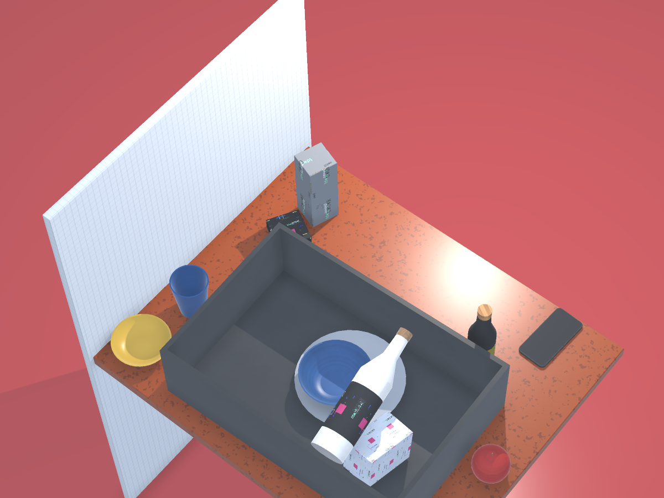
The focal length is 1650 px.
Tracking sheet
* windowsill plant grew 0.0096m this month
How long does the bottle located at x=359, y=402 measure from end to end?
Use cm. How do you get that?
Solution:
Distance ~ 332.4 cm
Opposite edges: (325, 455), (407, 330)
Apparent span = sqrt((407 - 325)**2 + (455 - 330)**2) = 149 px
Real span = distance * apparent span / focal length = 332.4 * 149 / 1650 = 30.0 cm
